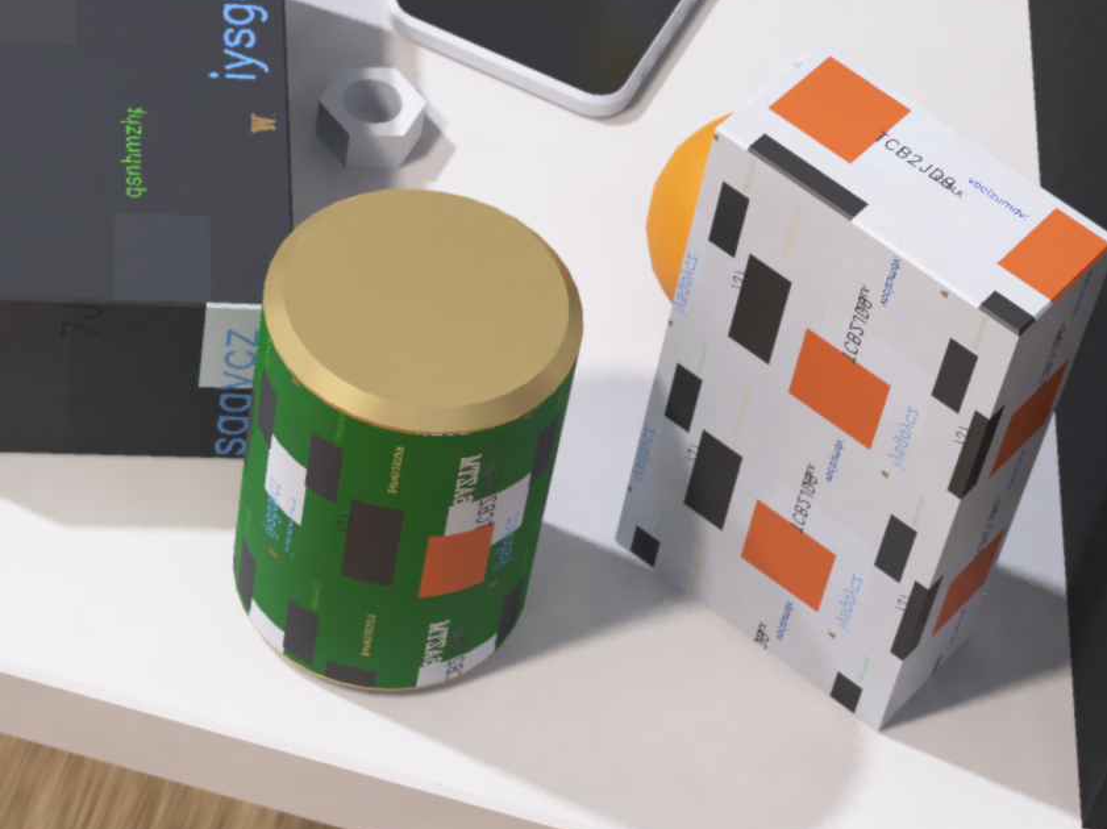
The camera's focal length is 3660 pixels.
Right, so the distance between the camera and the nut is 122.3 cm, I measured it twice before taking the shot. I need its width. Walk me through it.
Depth = 122.3 cm (as stated)
Edges: (317, 115), (423, 120)
Span in pixels = √((423 − 317)² + (120 − 115)²) = 106 px
Actual span = depth × span in pixels ÷ focal length = 122.3 × 106 ÷ 3660 = 3.5 cm
